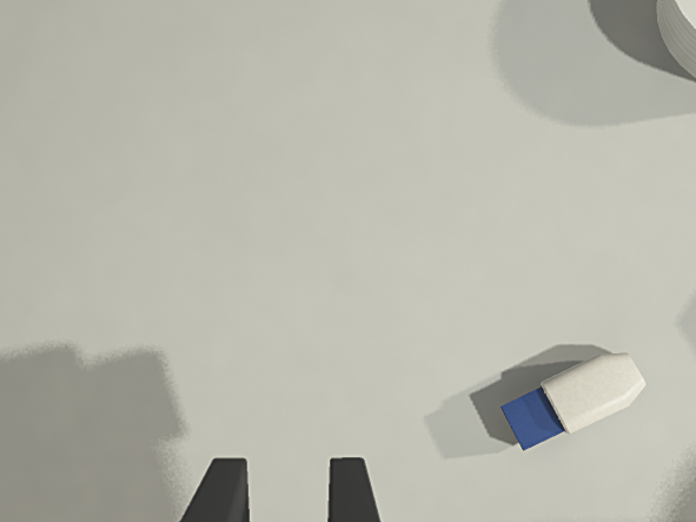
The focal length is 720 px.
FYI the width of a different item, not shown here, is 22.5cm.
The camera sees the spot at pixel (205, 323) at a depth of 21.5cm.
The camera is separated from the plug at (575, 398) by 17.4cm.
